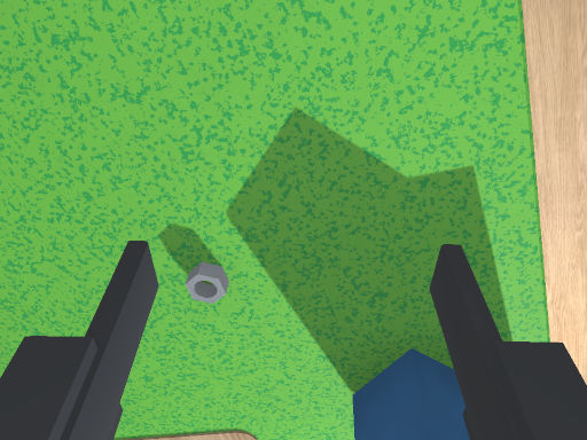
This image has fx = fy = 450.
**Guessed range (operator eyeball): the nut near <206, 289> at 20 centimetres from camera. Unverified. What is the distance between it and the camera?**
25 centimetres.

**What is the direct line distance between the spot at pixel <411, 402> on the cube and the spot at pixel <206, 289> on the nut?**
13 centimetres.

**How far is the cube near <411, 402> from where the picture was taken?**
25 centimetres.

